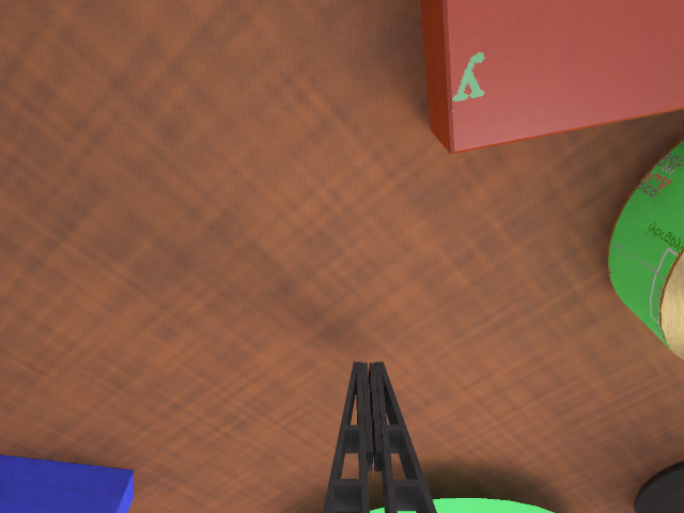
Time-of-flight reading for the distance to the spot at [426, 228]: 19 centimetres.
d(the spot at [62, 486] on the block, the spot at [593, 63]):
34.7 centimetres
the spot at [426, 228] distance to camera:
19 centimetres
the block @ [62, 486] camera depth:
25.8 centimetres
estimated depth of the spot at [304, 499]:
30.3 centimetres
